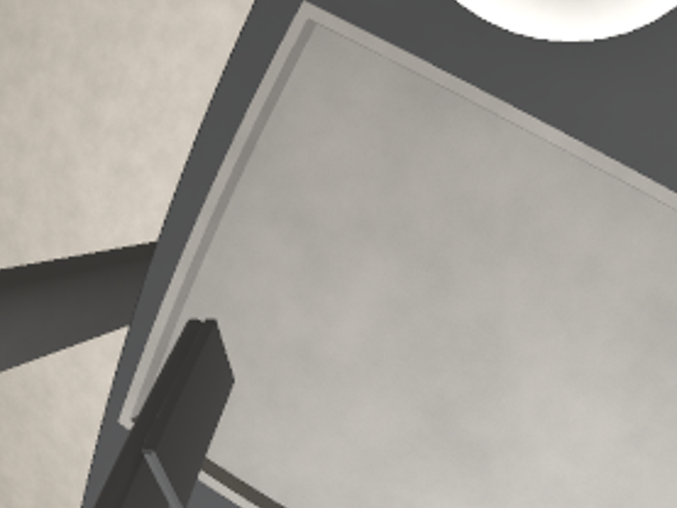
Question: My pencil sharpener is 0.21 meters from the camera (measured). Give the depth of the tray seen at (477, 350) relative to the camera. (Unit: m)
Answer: 0.319

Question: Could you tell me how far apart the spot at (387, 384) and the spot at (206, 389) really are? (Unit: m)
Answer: 0.24

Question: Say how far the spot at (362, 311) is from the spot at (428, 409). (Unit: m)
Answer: 0.058

